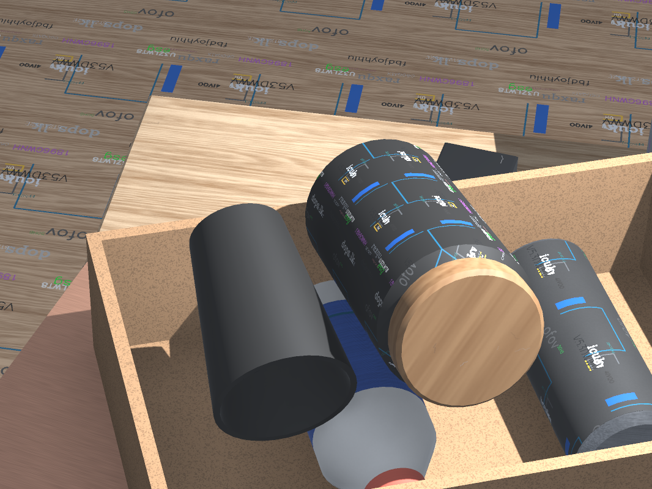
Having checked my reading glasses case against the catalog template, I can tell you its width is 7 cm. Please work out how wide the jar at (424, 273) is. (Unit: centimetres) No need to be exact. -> Approx. 7 cm.
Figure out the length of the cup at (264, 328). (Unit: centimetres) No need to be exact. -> Approx. 11 cm.
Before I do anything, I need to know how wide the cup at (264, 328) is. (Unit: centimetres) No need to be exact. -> Approx. 6 cm.
